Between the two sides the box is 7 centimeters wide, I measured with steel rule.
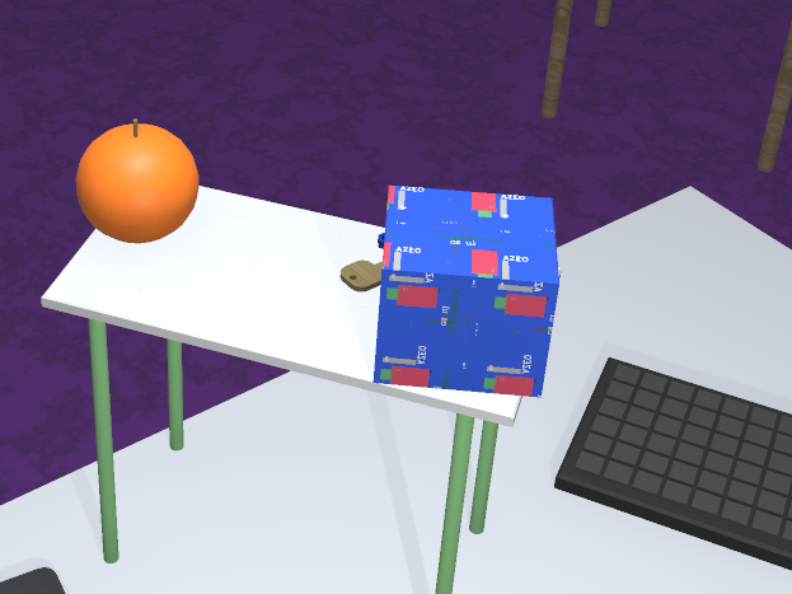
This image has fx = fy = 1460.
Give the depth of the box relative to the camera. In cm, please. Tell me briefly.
It's 57.9 cm away.
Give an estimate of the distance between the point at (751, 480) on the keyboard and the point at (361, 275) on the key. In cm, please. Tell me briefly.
Straight line: 27.8 cm.
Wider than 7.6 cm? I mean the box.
No
